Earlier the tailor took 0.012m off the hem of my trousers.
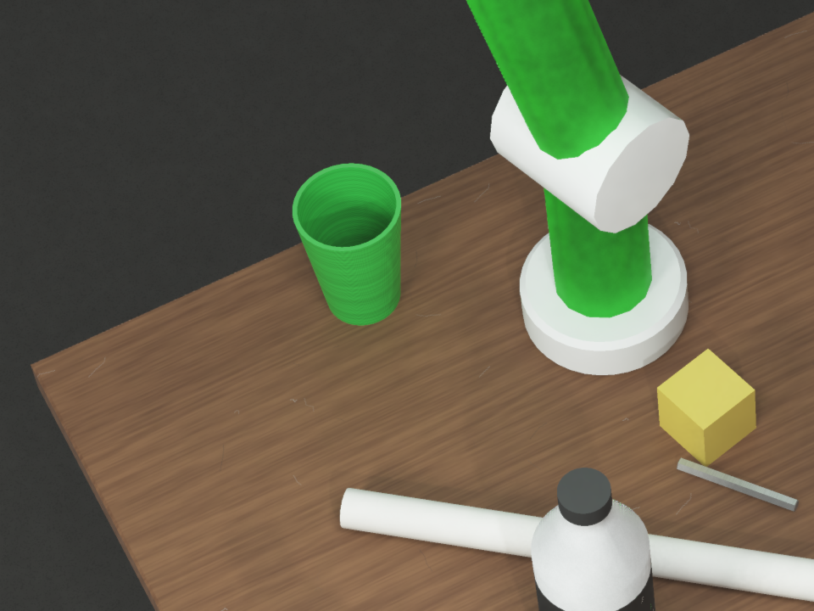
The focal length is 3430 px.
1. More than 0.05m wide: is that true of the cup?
Yes.
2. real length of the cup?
0.11m.
